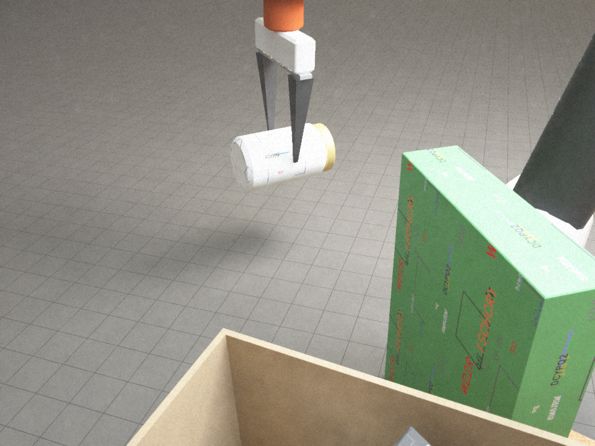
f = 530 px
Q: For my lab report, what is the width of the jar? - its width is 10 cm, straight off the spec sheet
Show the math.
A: Real span: about 10.0 cm (as stated)
No estimate is needed, so the answer is 10.0 cm.
